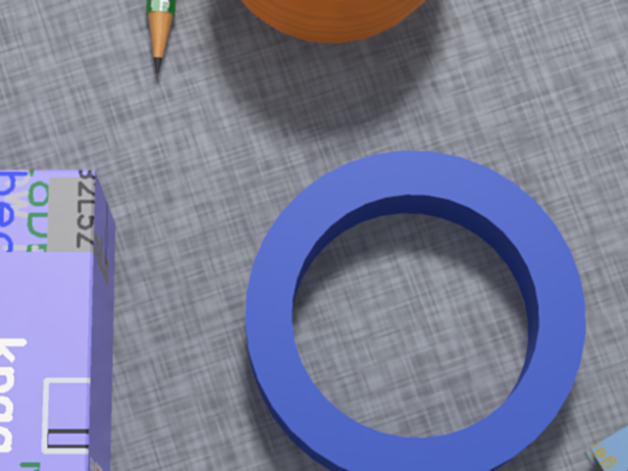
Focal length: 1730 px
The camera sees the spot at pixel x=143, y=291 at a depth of 22 in.
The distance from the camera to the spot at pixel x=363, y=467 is 21 in.
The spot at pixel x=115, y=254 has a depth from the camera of 22 in.
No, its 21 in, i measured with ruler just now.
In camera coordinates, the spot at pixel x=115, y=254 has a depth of 21 in.
